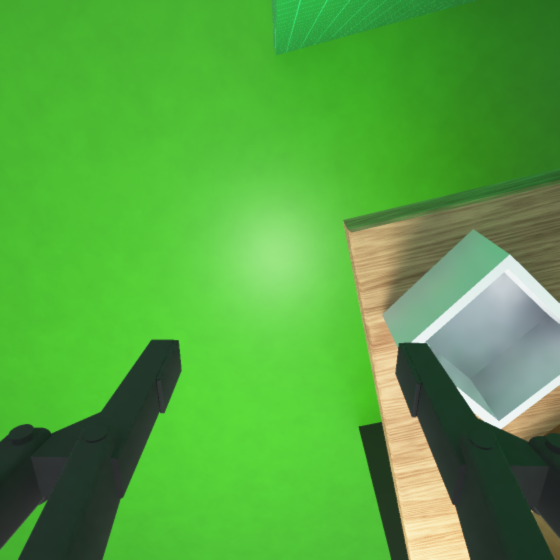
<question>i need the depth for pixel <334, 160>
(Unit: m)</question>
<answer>Pixel <334, 160> sits about 1.021m away.</answer>
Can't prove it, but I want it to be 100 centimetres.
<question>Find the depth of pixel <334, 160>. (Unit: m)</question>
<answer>It's roughly 1.021m from the lens.</answer>
